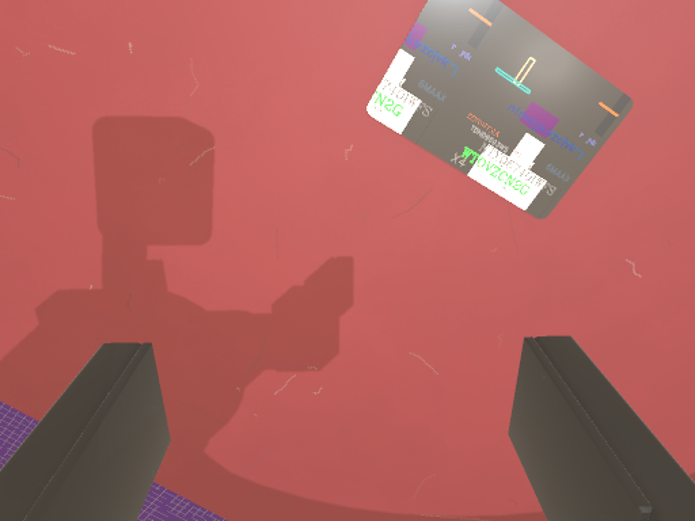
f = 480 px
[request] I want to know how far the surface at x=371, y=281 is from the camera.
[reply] 20.3 cm
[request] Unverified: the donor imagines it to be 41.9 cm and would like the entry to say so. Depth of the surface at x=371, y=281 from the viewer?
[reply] 20.3 cm
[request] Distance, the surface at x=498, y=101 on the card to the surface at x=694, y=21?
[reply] 7.1 cm
